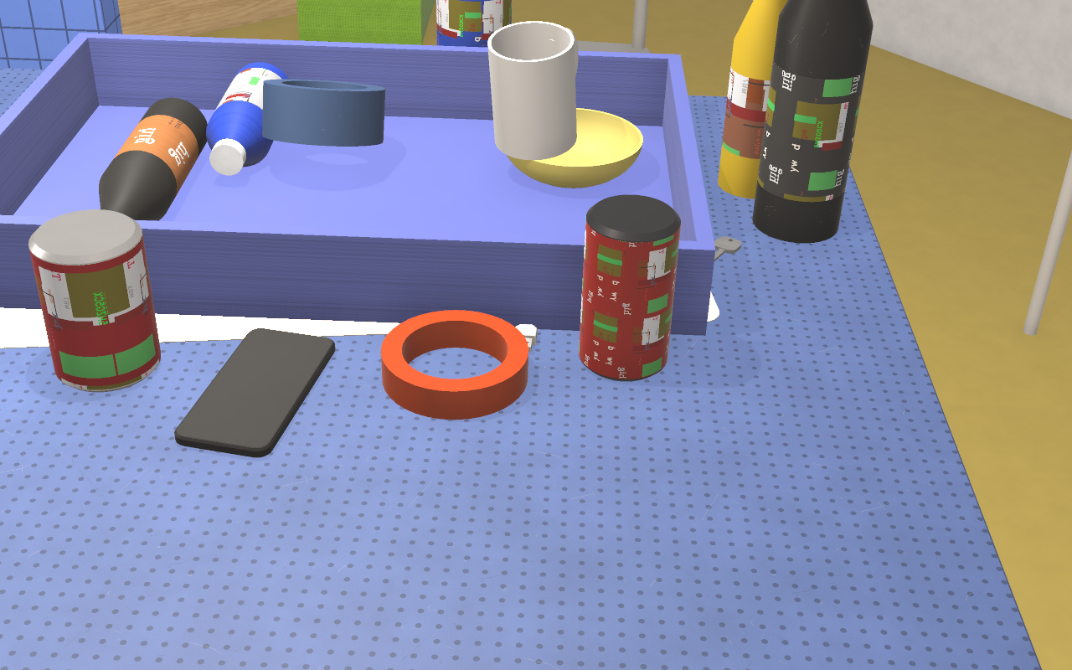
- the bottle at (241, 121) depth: 1186 millimeters.
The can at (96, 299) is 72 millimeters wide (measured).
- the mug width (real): 72 millimeters.
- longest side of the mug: 123 millimeters.
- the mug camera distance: 1115 millimeters.
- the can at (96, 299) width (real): 72 millimeters.
